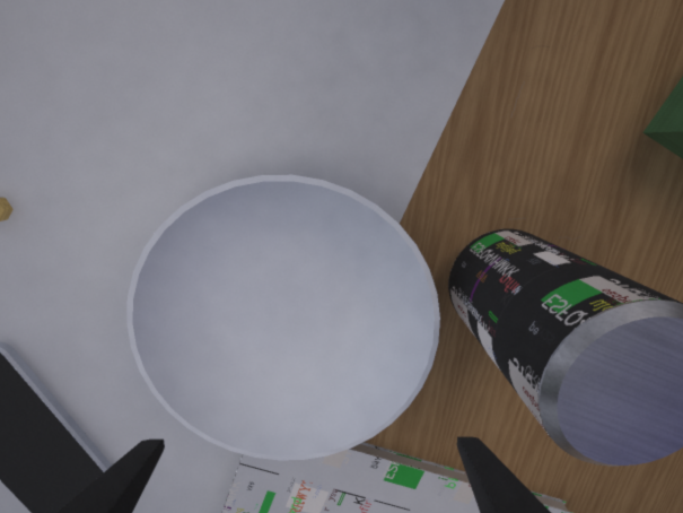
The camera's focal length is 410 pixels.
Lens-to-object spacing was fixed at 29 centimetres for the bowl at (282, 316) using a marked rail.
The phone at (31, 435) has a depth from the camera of 31 centimetres.
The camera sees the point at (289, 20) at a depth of 24 centimetres.
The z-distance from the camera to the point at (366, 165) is 27 centimetres.
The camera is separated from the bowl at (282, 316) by 29 centimetres.
